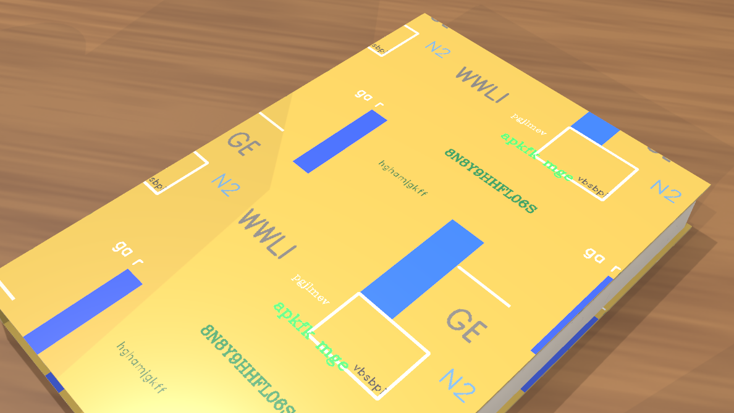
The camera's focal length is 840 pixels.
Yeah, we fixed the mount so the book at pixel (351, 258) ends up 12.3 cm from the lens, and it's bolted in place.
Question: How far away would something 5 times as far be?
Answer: 61.5 cm

